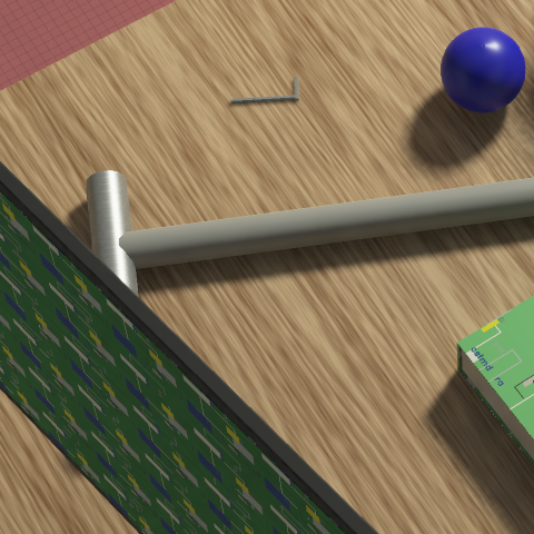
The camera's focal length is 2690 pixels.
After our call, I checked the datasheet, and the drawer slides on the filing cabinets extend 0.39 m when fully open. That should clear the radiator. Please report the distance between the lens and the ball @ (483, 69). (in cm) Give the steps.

Actual span ≈ 5.5 cm
Opposite edges: (441, 69), (524, 69)
Span in the image = 524 - 441 = 83 px
Distance = focal length * actual span / span in the image = 2690 * 5.5 / 83 = 178.3 cm
